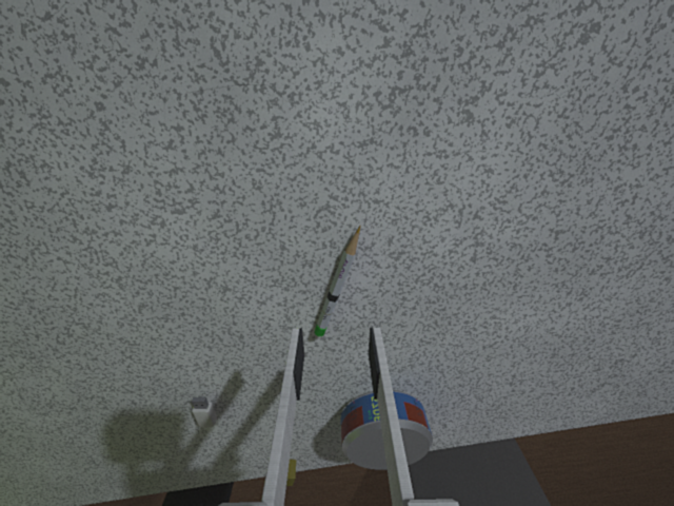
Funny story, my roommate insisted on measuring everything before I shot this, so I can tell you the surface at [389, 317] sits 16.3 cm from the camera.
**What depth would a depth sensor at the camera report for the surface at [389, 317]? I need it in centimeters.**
16.3

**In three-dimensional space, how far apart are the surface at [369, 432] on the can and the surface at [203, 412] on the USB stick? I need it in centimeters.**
11.6

